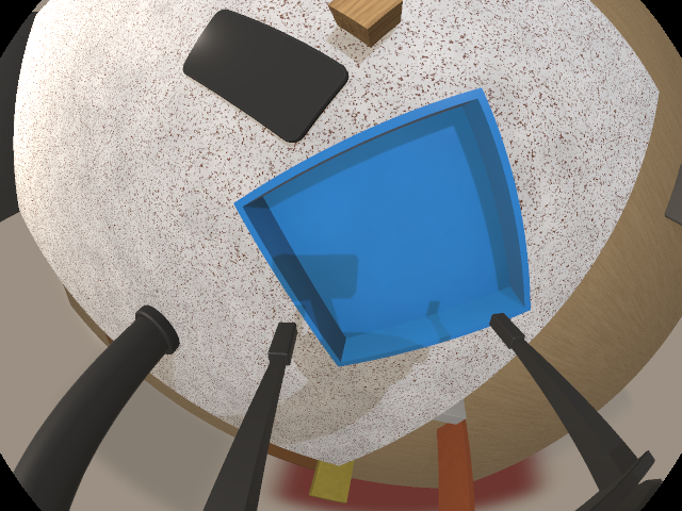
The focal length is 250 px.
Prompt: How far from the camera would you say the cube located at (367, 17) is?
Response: About 94 millimetres

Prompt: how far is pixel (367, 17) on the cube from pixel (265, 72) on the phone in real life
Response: About 82 millimetres

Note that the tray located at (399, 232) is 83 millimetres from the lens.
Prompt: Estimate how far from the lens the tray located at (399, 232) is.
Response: 83 millimetres

